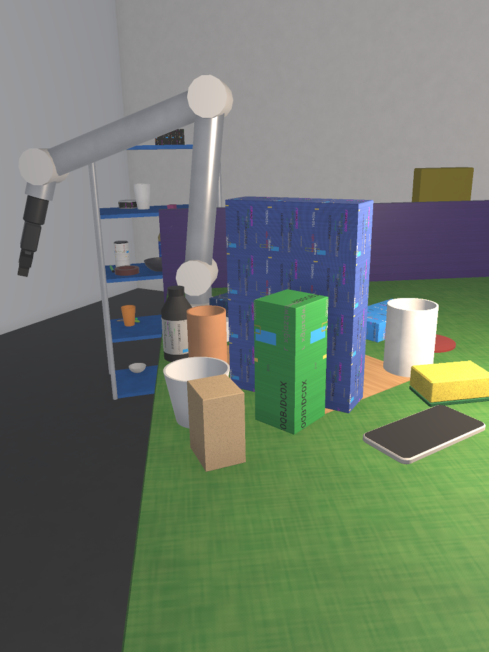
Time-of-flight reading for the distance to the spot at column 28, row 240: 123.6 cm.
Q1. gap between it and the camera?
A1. Using the given value, 123.6 cm.

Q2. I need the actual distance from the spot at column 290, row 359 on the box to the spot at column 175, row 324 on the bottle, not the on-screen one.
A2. It comes to 32.2 cm.

